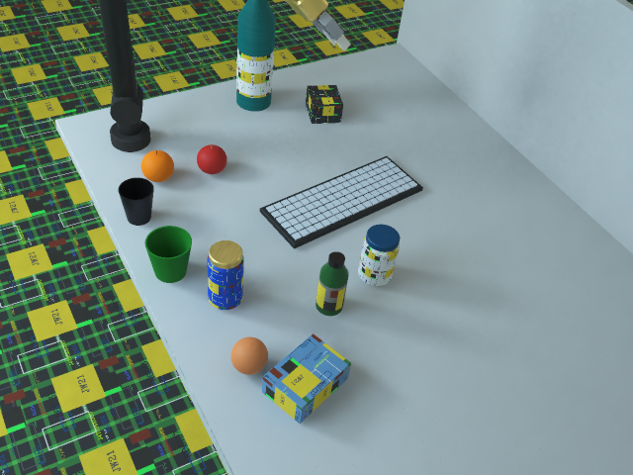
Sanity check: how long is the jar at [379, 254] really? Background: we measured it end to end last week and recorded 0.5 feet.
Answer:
0.5 feet
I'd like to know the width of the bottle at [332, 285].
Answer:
0.2 feet
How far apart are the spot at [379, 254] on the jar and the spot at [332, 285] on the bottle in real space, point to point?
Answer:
0.5 feet
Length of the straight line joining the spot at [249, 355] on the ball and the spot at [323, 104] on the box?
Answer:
3.1 feet
